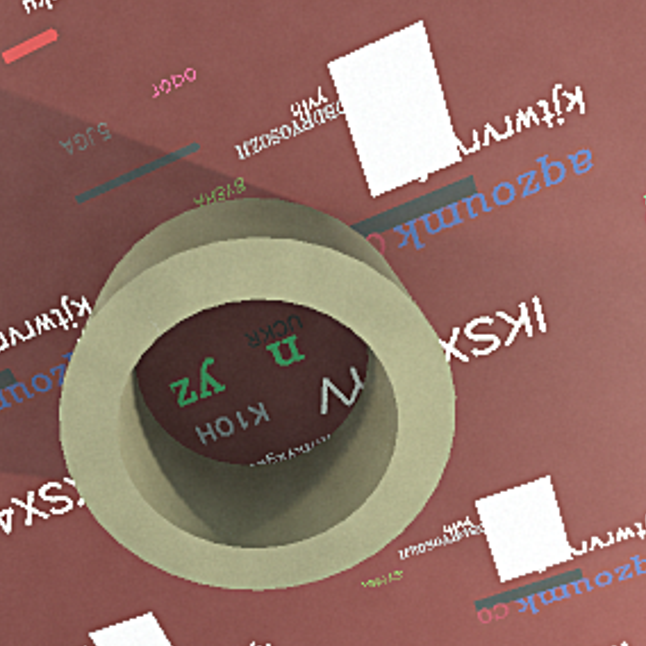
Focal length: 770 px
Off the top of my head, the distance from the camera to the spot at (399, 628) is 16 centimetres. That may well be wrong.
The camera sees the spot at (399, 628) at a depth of 29.6 centimetres.
